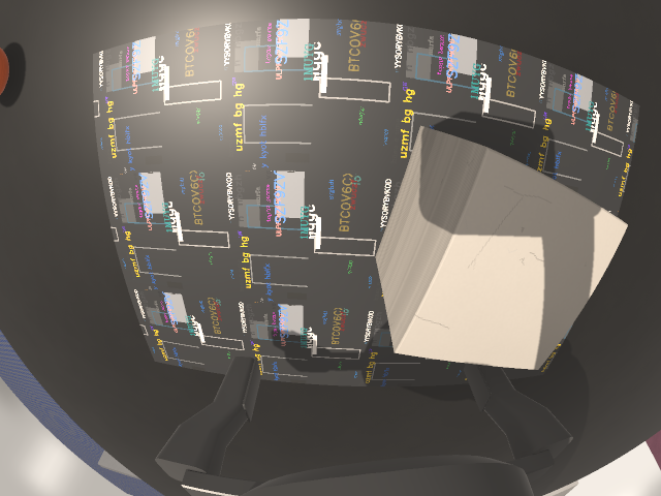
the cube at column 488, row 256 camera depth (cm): 5.8
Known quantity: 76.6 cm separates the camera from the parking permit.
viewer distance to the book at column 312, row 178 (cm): 10.2
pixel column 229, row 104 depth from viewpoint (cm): 9.1
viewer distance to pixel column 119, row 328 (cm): 16.3
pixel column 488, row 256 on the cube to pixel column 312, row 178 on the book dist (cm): 6.4
